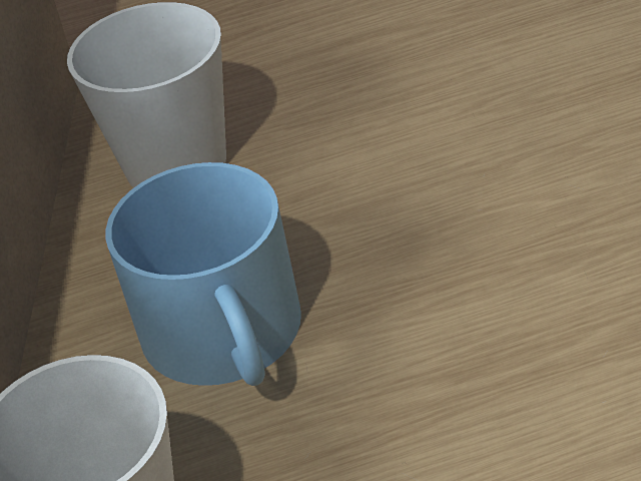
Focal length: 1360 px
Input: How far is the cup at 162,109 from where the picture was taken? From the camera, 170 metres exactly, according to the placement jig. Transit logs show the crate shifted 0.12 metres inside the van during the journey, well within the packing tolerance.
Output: It looks closer to 0.772 metres, so I'd double-check that 170 metres.
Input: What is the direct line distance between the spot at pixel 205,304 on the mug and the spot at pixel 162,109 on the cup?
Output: 0.152 metres
